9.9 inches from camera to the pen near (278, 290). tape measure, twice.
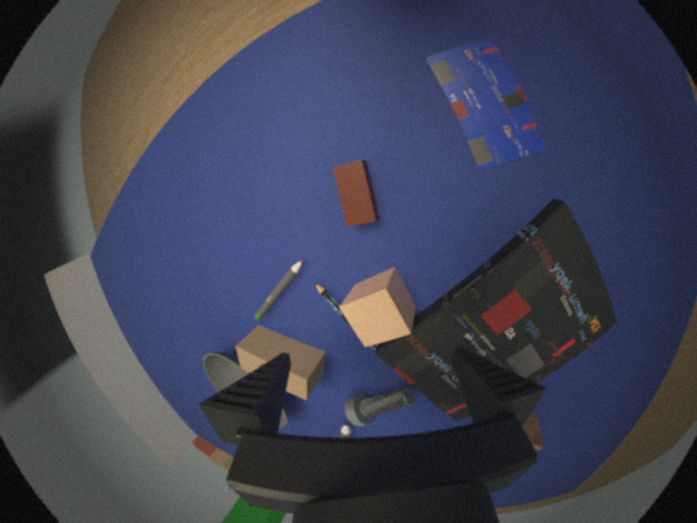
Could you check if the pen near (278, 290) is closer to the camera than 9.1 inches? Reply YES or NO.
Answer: NO
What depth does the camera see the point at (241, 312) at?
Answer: 12 inches
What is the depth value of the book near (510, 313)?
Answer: 6.5 inches
